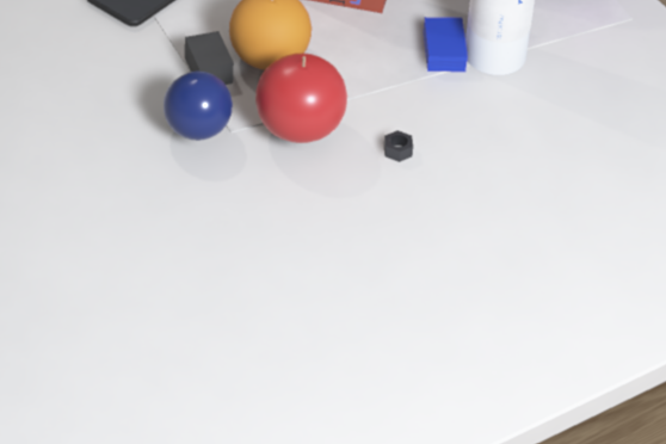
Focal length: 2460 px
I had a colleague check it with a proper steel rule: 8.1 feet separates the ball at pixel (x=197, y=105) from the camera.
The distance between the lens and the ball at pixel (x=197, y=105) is 8.1 feet.
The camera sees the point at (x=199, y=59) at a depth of 8.4 feet.
